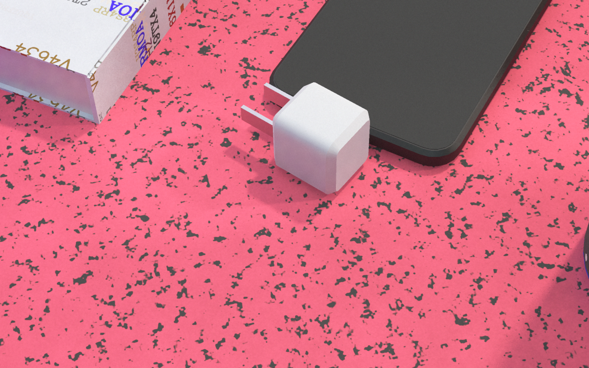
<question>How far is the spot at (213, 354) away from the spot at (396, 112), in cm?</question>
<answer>10.8 cm</answer>
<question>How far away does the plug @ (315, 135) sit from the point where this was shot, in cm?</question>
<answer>39.1 cm</answer>
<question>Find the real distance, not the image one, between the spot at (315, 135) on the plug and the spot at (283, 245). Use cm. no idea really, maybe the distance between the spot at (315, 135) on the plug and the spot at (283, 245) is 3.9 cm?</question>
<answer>3.7 cm</answer>
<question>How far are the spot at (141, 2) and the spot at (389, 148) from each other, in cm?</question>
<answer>10.2 cm</answer>
